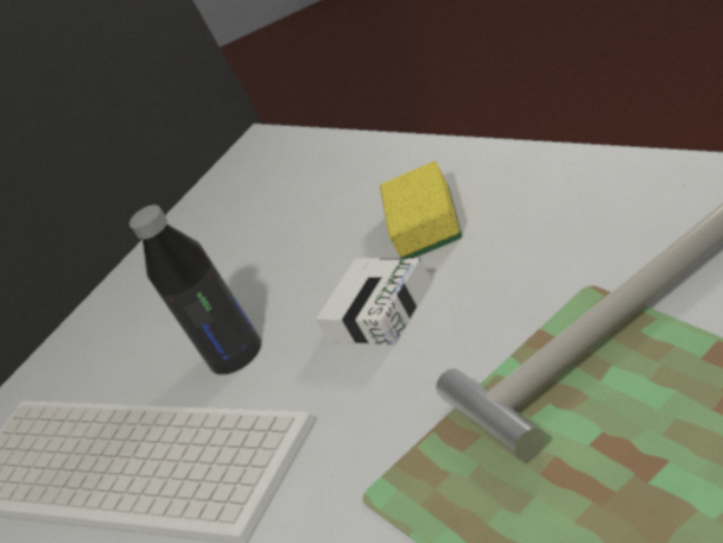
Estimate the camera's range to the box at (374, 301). I'd say 1.182 m.
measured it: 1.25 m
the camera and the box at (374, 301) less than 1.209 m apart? nope
